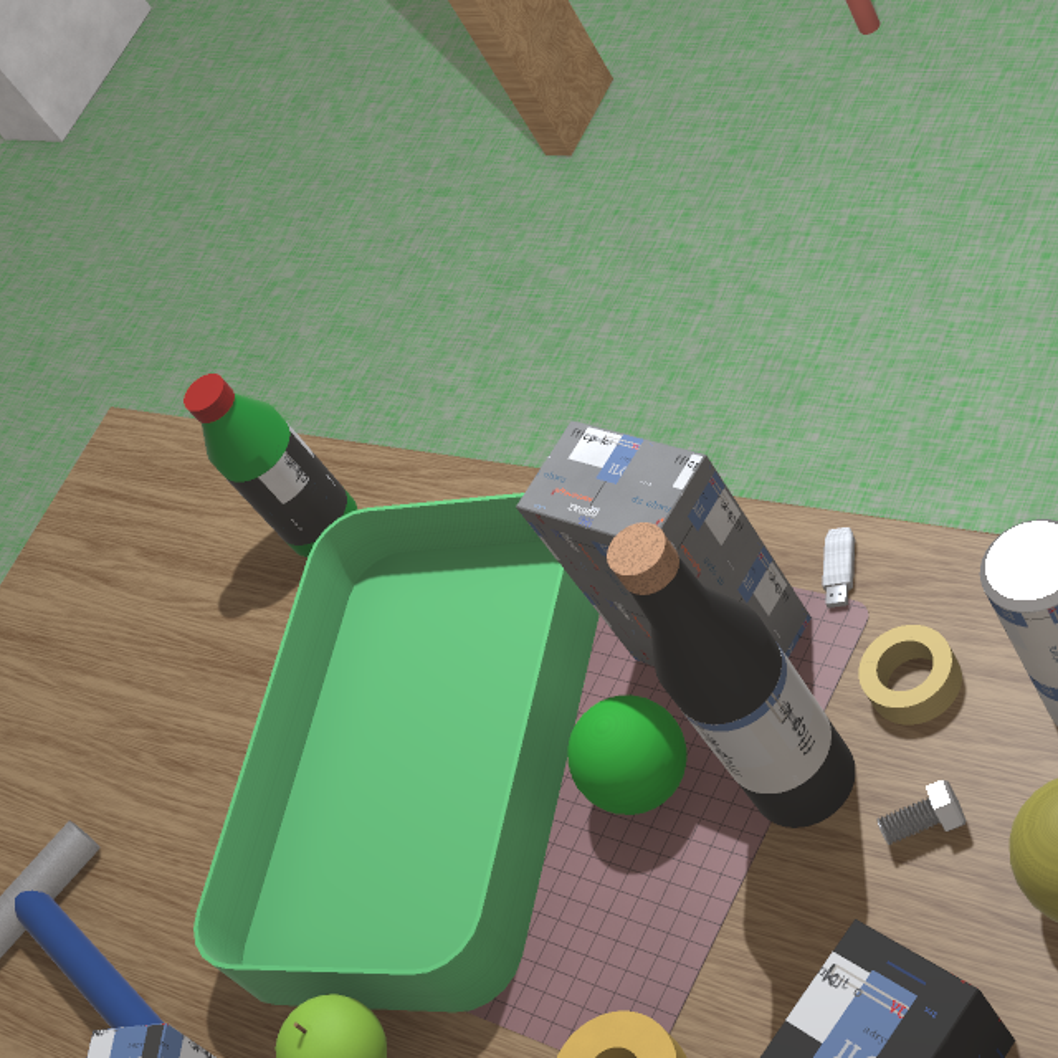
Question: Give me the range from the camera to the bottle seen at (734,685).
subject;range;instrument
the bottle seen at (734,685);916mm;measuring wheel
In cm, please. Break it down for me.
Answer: Distance ≈ 91.6 cm (given)
There's nothing to calculate: the depth is 91.6 cm.
